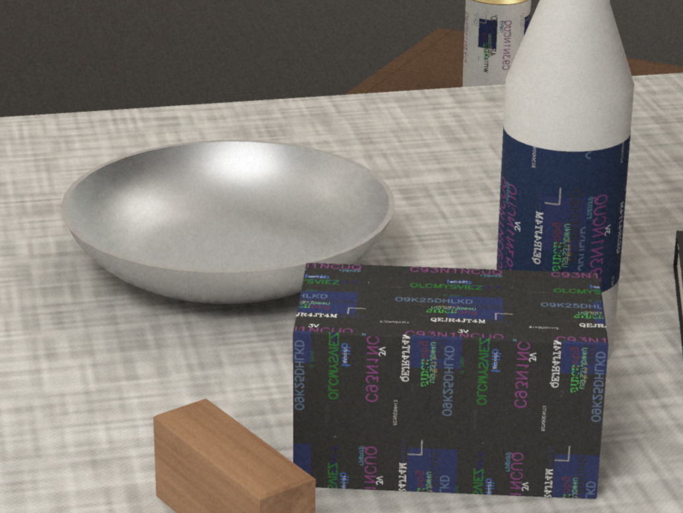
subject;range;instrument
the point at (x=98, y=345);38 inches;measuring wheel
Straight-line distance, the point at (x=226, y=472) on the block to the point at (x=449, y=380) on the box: 4.2 inches.
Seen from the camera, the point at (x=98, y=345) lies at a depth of 38 inches.
